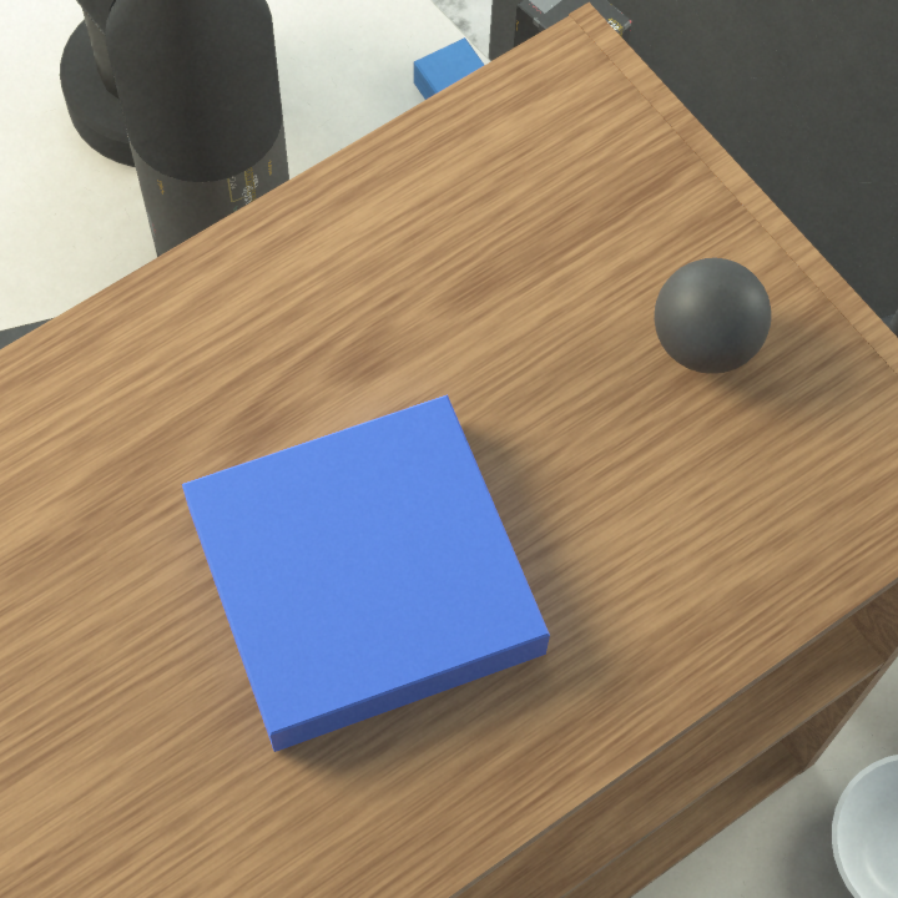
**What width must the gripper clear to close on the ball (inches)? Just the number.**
1.7

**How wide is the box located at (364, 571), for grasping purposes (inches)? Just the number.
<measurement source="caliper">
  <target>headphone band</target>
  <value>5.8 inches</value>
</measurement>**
4

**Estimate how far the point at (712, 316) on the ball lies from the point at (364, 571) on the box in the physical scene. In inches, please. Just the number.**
6.1

